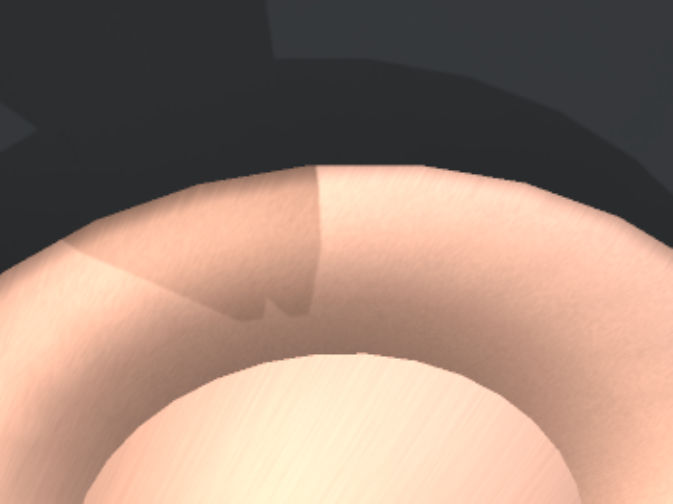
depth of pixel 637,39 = 13 centimeters
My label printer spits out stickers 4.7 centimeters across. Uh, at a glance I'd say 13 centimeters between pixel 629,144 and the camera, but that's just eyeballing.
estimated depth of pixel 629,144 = 14 centimeters
